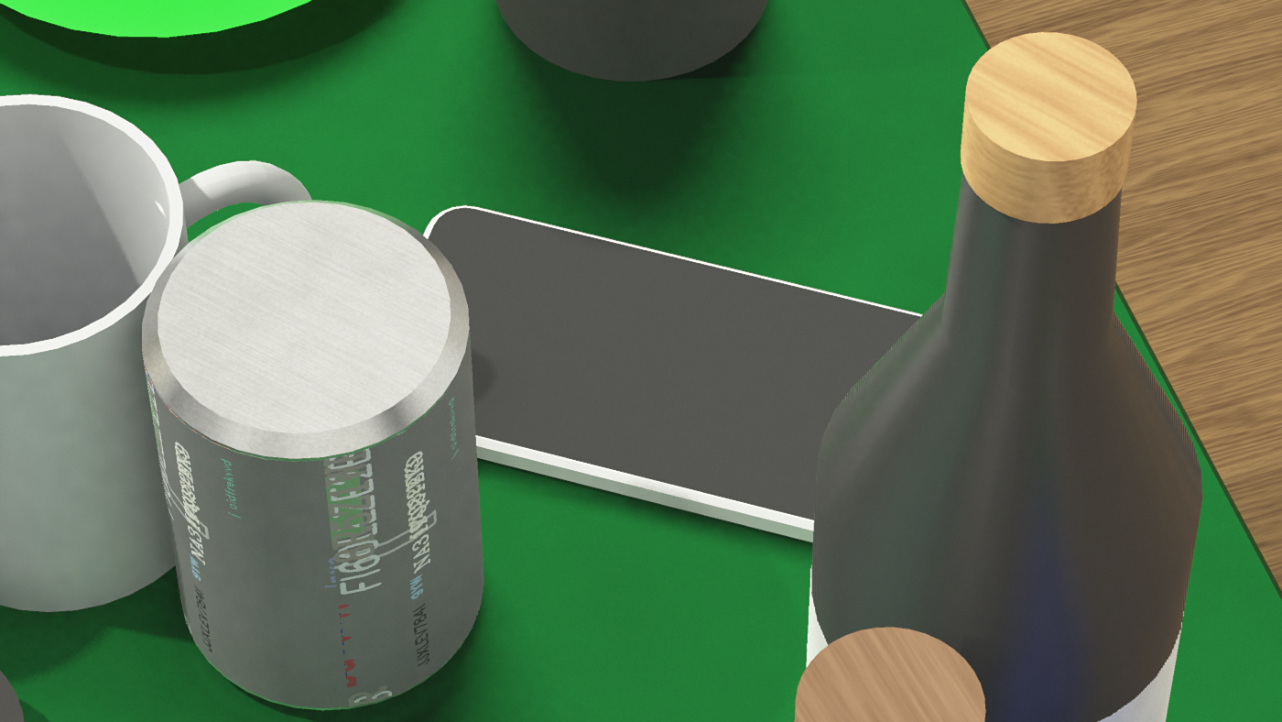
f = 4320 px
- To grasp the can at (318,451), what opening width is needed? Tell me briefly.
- Just about 7.3cm.
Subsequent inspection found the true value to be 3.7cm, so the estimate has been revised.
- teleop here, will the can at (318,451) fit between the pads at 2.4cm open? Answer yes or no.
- no
